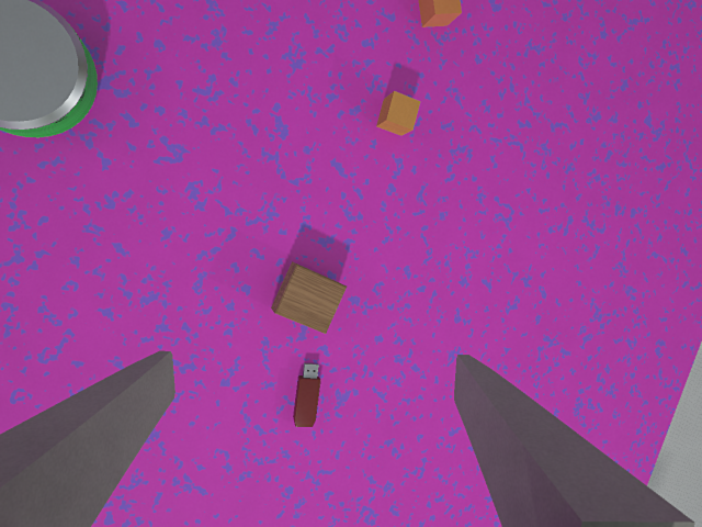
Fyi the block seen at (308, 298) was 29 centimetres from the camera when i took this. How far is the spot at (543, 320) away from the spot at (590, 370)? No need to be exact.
7 centimetres

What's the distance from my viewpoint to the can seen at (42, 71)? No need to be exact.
23 centimetres

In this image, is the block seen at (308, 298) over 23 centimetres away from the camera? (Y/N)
Y

